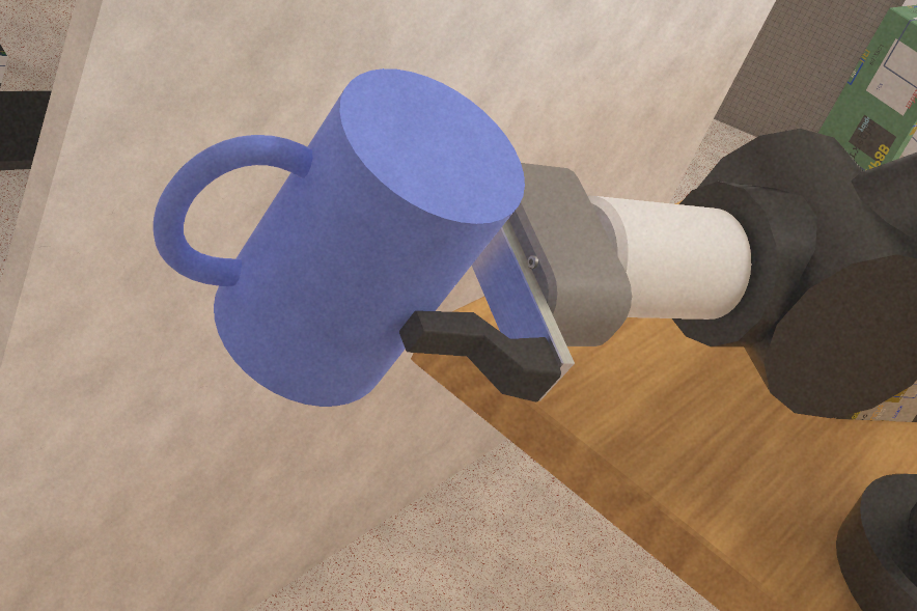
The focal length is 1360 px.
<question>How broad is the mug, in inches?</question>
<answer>4.7 in</answer>
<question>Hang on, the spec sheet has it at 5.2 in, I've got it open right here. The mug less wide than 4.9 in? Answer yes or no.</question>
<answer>no</answer>
